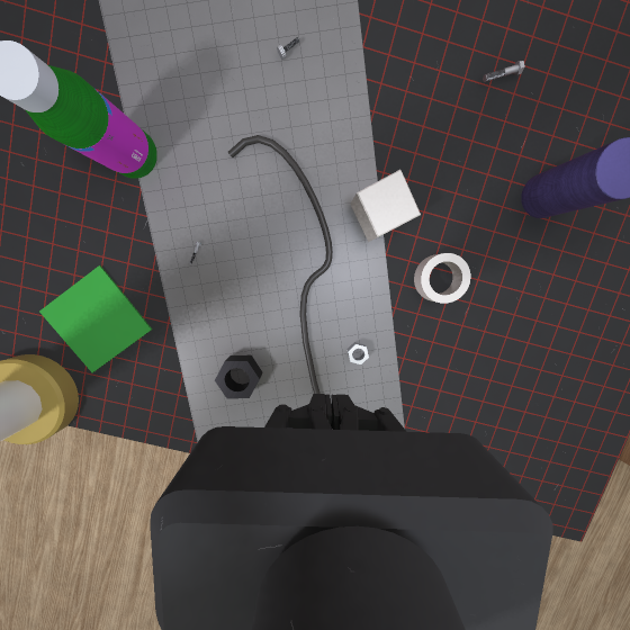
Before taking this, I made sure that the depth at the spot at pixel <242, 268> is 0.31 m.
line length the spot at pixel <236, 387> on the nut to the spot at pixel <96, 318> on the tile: 0.17 m
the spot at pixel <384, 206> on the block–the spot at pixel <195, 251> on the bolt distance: 0.196 m
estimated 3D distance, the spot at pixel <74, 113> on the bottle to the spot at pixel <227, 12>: 0.187 m
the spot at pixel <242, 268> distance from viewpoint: 0.31 m
